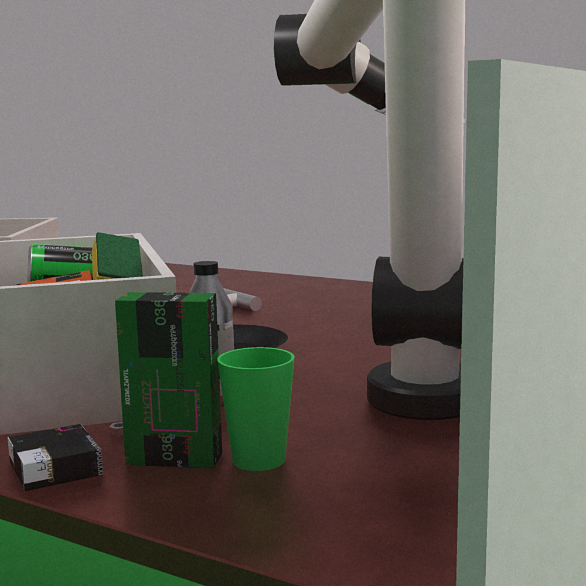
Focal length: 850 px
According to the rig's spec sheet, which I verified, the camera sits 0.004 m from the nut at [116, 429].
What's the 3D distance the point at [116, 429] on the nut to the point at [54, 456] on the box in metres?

0.128 m.

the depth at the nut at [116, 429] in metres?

Roughly 0.96 m. The 0.004 m figure must have the wrong number or unit.

